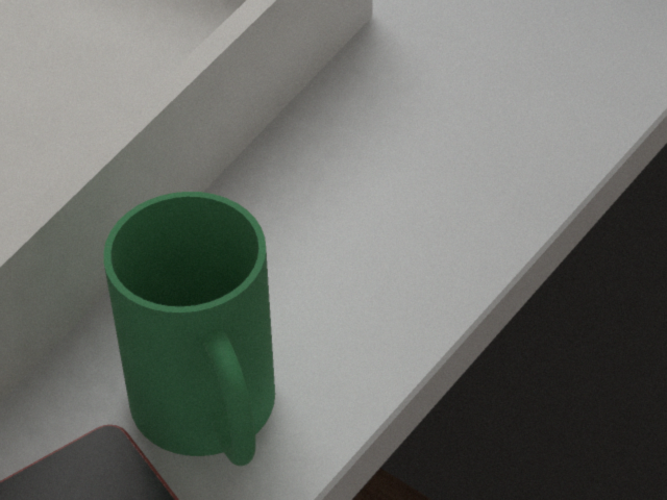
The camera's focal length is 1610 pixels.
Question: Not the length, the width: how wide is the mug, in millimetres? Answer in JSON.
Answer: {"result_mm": 64}

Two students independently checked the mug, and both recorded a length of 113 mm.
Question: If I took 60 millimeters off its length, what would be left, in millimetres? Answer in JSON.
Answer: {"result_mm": 53}

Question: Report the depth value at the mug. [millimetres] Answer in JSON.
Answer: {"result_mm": 618}

